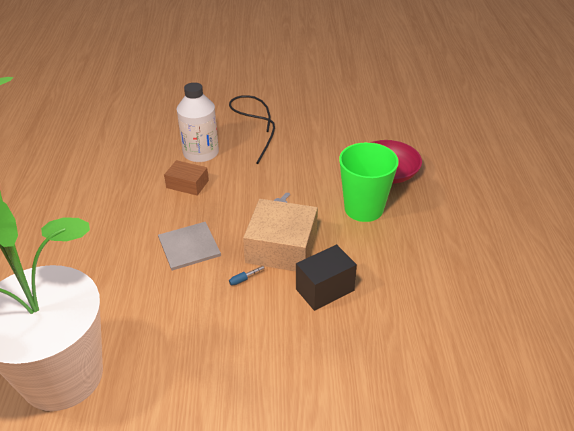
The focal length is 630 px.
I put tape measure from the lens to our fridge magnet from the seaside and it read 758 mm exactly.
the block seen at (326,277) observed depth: 827 mm.
